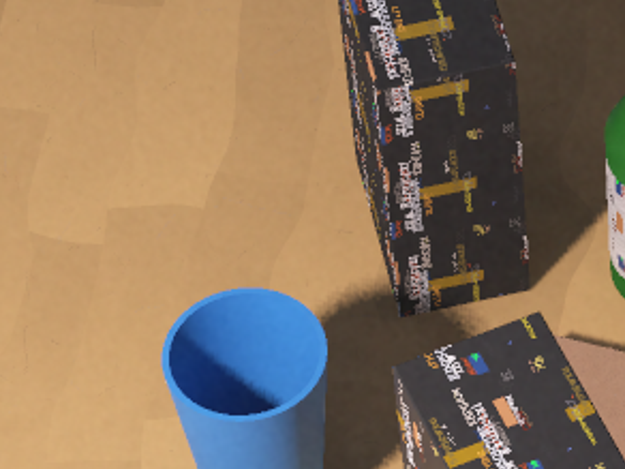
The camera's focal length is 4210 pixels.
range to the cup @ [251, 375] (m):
1.8
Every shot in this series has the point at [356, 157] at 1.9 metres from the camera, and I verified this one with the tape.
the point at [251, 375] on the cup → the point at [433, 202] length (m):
0.11
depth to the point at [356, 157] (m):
1.9
